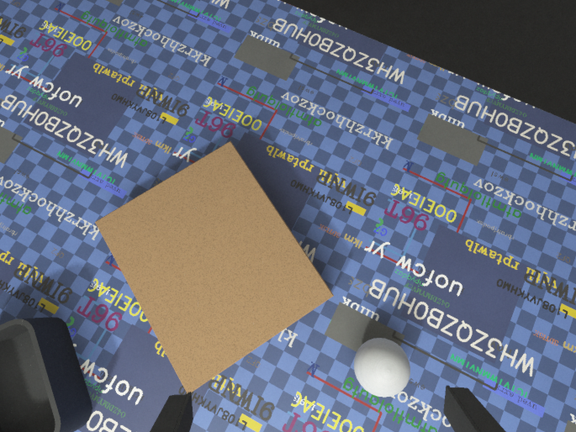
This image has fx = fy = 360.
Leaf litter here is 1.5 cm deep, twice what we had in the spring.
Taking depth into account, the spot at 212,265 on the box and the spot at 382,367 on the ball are 15.1 cm apart.
